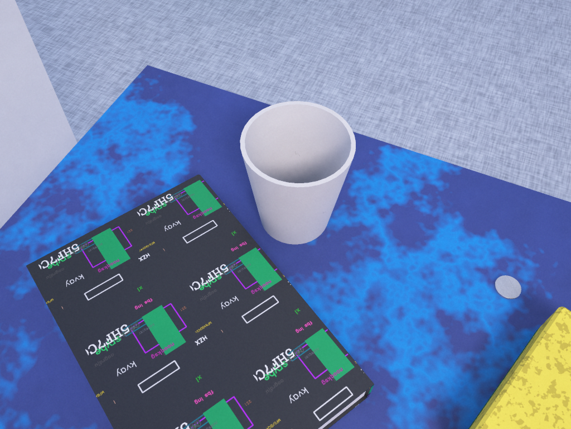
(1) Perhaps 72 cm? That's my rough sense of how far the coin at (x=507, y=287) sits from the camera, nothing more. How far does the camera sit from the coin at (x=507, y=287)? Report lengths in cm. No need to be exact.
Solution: about 38 cm
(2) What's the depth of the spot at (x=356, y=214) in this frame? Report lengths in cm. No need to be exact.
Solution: about 42 cm
